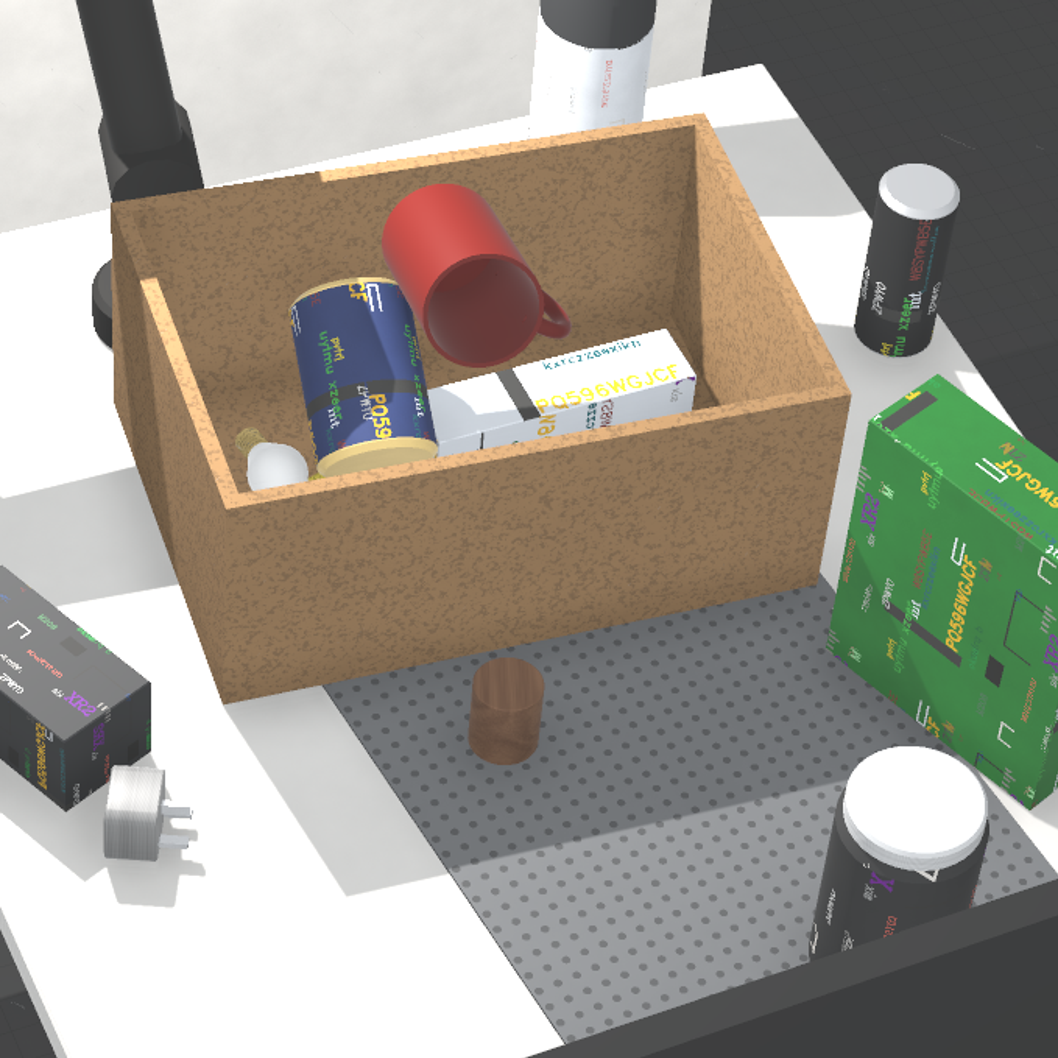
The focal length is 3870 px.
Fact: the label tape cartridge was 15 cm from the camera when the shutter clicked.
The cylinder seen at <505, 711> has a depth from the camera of 226 cm.
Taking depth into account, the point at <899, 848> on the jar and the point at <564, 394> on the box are 49 cm apart.
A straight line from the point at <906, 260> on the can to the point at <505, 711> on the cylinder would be 45 cm long.
